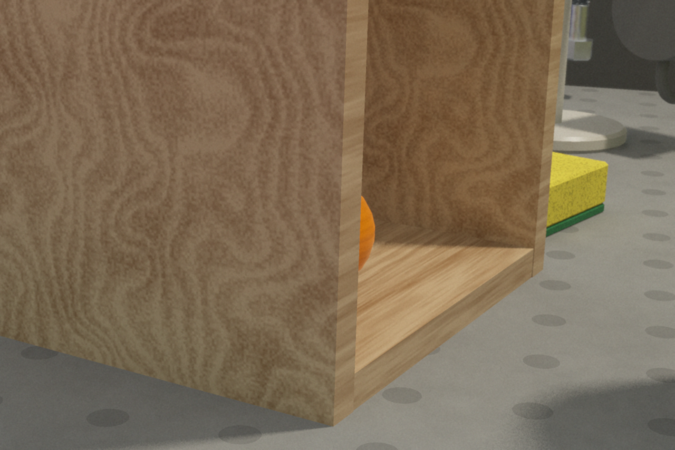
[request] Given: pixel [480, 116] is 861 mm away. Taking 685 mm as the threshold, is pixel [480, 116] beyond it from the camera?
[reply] yep
